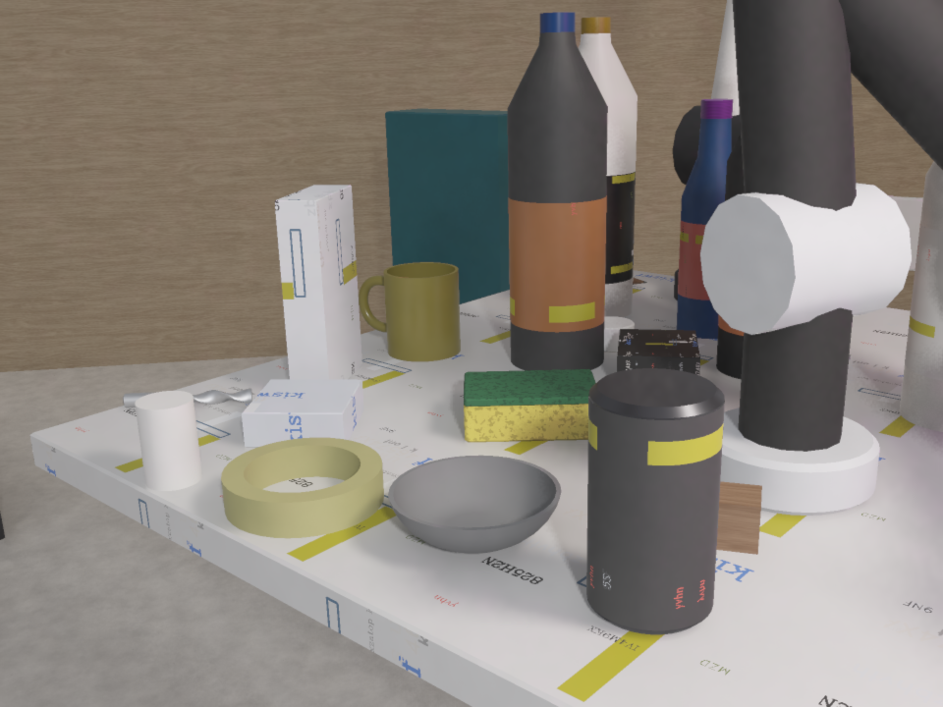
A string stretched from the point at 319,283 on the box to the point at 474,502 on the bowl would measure 27 cm.
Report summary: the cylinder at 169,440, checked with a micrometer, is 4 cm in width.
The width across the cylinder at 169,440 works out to 4 cm.
